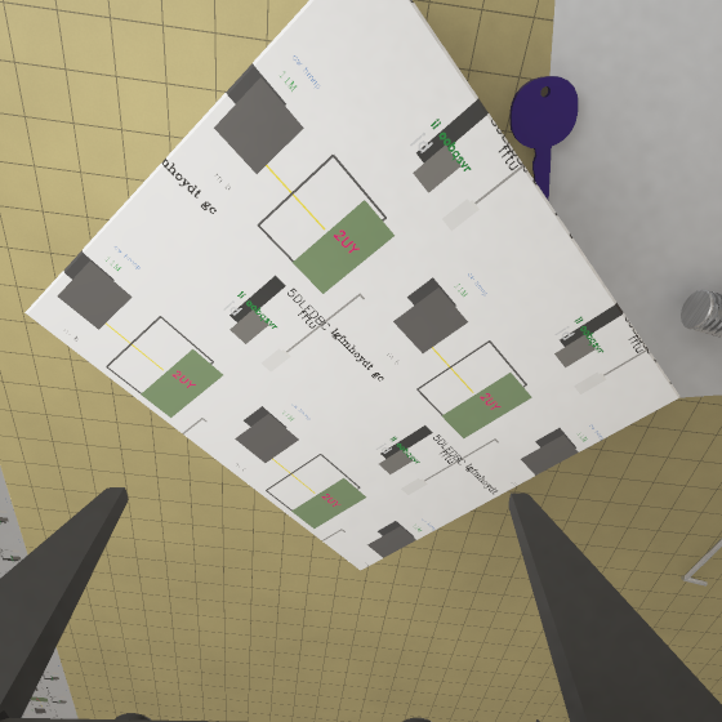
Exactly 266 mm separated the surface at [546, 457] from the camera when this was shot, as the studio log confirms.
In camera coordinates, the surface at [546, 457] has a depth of 266 mm.
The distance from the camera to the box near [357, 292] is 222 mm.
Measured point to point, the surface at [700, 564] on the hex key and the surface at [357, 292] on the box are 459 mm apart.
